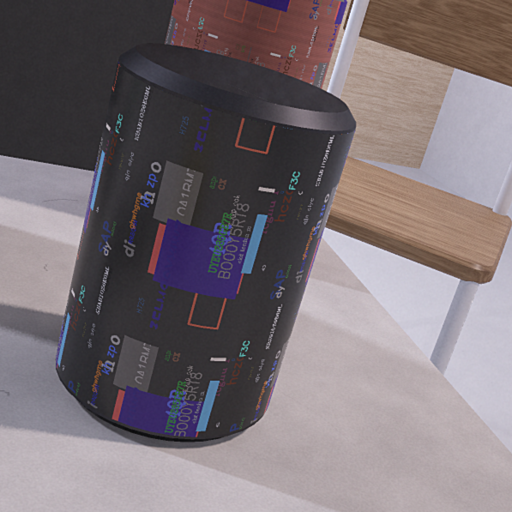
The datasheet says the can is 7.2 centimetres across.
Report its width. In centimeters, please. 7.2 centimetres
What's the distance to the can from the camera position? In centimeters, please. That's 23.7 centimetres.
